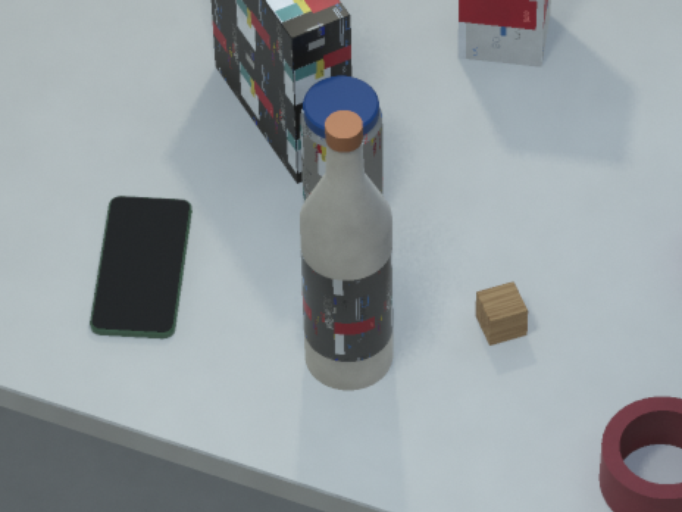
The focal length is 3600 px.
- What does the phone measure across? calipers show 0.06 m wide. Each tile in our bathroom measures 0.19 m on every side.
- 0.06 m
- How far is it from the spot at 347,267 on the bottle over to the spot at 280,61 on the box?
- 0.21 m
